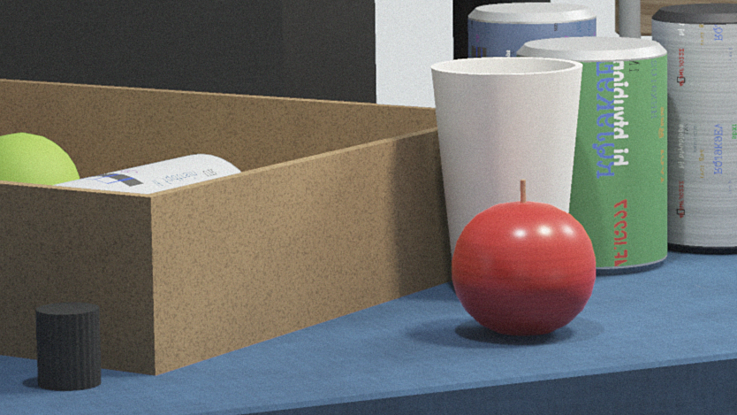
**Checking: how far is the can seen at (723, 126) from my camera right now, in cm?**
142.6

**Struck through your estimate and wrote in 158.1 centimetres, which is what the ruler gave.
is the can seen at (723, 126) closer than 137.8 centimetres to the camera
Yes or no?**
no

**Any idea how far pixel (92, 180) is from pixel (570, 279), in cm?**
23.9

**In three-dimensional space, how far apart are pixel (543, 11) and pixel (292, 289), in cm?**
28.4

